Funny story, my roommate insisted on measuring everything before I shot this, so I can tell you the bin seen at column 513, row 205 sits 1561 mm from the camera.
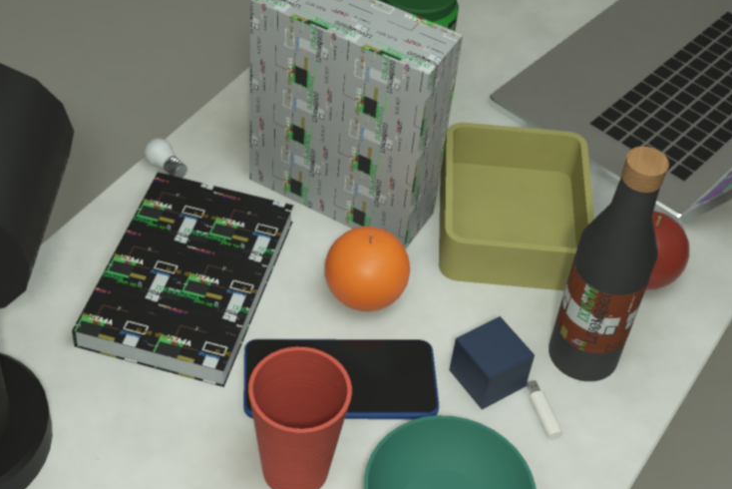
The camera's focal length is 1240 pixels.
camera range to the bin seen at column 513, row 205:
1561 mm
